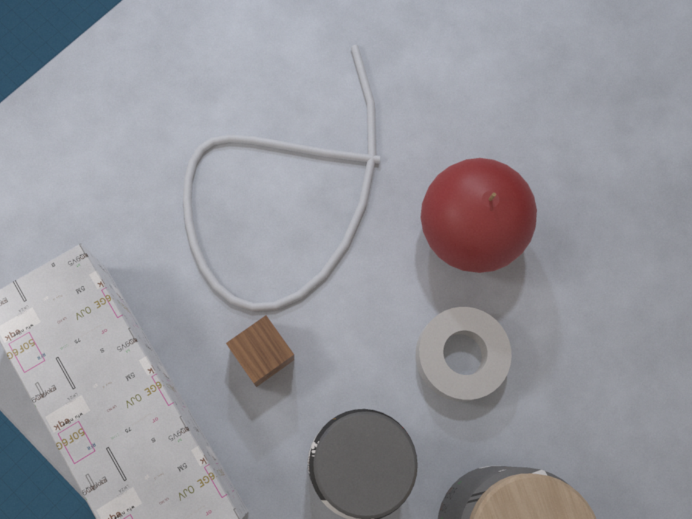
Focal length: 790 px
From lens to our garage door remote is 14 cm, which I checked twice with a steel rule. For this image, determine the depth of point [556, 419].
Depth: 57.8 cm.
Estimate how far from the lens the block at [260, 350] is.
It's 54.4 cm away.
